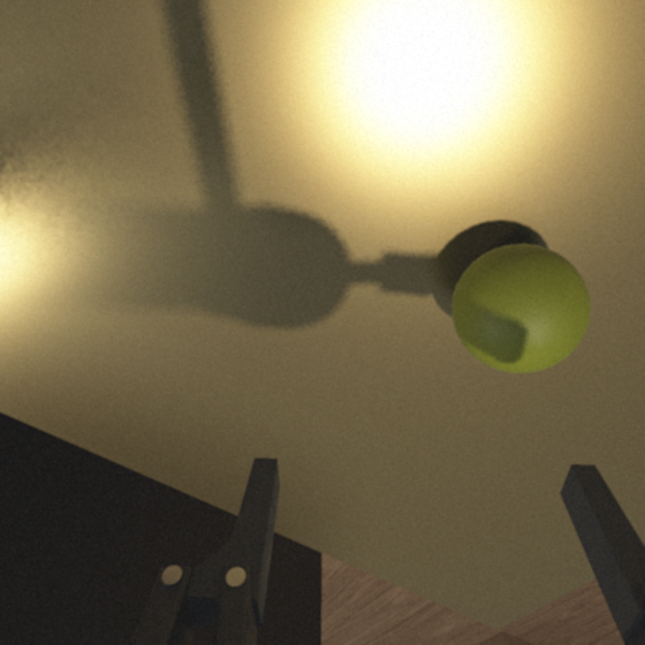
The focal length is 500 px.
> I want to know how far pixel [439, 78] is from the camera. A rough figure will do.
about 19 centimeters
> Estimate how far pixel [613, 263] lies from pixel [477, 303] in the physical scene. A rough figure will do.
about 9 centimeters
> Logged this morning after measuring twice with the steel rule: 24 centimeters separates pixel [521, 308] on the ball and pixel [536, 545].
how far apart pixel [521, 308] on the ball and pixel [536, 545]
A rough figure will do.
24 centimeters
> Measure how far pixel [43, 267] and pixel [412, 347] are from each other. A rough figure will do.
about 18 centimeters
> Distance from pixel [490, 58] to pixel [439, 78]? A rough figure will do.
about 2 centimeters
